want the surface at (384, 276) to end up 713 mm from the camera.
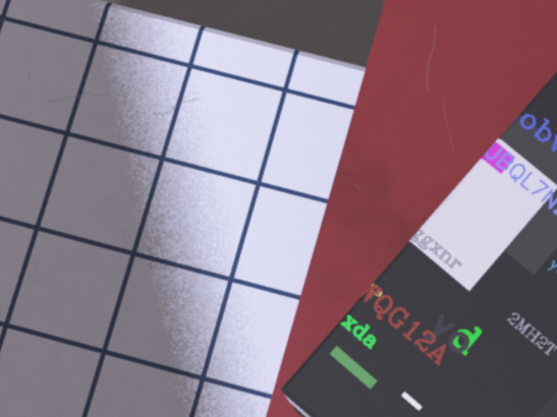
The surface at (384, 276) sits 311 mm from the camera.
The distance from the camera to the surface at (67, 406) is 409 mm.
